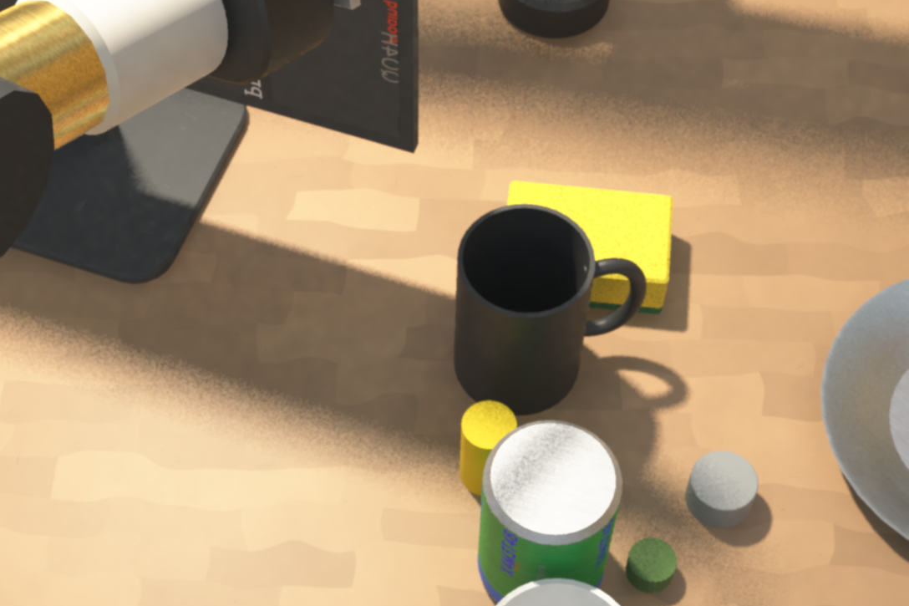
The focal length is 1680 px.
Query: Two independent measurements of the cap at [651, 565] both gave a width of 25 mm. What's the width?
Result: 25 mm
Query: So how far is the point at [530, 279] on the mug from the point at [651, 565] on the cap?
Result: Roughly 177 mm
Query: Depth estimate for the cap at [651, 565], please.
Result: Roughly 879 mm
